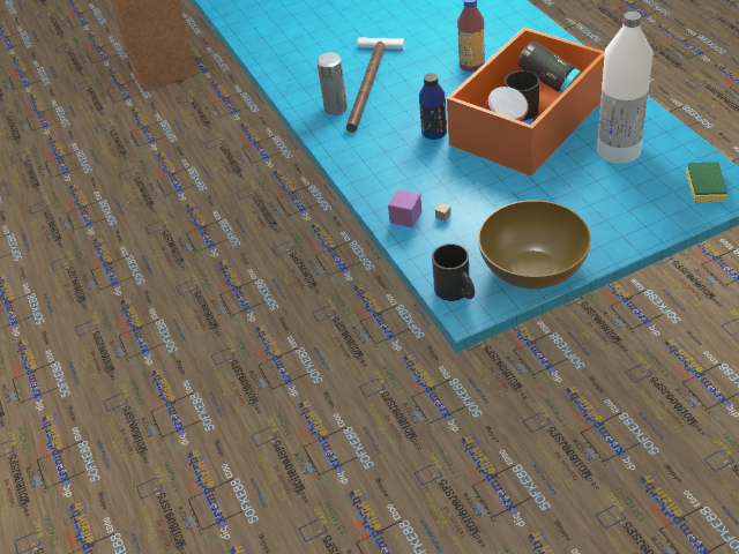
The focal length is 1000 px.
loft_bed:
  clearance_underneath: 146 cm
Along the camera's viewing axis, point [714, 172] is 194 cm out.
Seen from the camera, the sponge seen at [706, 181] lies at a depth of 193 cm.
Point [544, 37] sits 216 cm from the camera.
